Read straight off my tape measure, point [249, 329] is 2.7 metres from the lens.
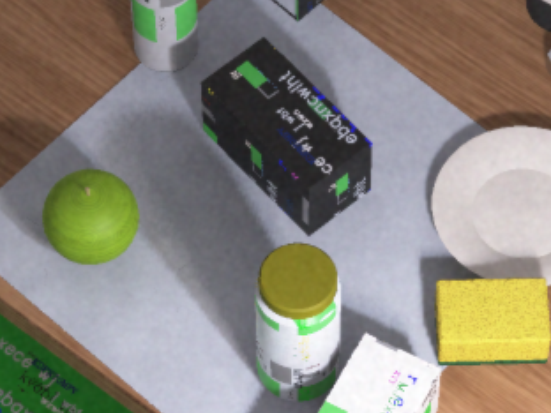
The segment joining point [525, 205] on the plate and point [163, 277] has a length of 0.3 metres.
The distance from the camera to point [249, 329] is 2.7 metres.
